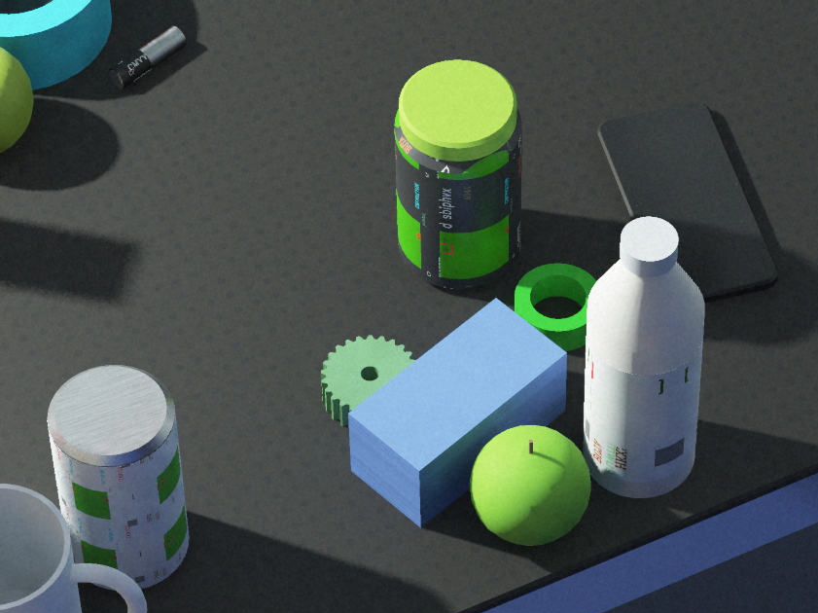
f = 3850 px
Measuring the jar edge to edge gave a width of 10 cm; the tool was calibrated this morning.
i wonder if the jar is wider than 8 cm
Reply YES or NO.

YES.

